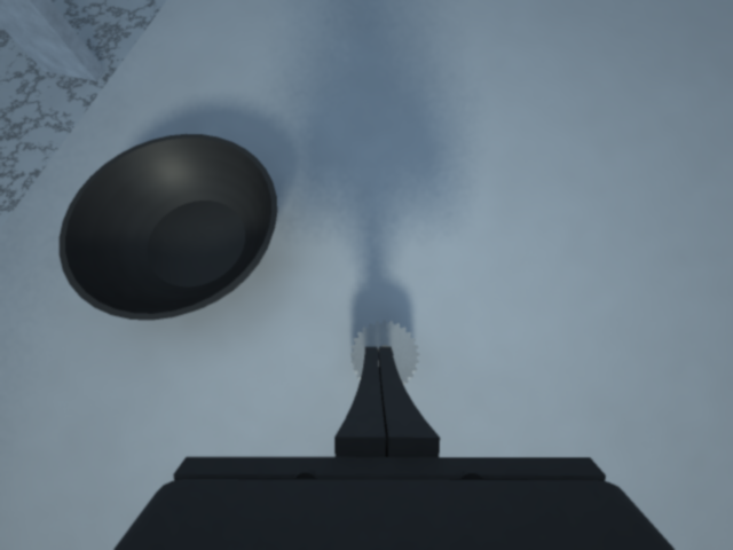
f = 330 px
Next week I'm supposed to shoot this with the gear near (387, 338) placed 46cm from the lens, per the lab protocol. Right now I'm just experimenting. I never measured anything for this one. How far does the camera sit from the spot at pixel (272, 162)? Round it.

22cm

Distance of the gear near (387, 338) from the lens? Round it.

16cm

